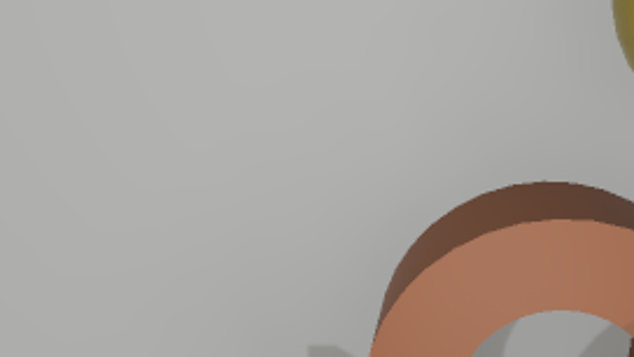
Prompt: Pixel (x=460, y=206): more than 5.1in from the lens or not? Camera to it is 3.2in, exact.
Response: No

